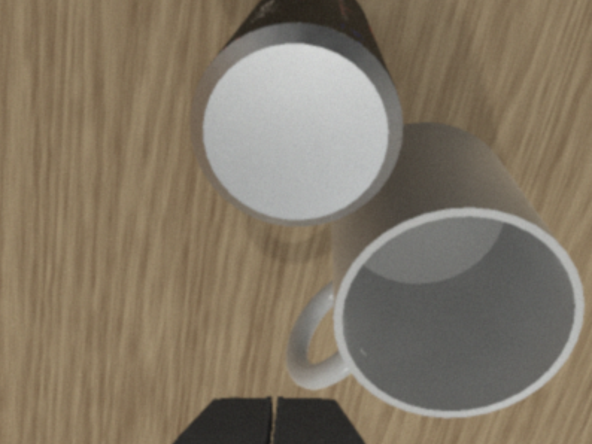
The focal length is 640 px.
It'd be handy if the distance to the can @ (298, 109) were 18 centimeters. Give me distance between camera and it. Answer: About 15.1 centimeters
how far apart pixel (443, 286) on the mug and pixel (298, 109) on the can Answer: About 18.8 centimeters
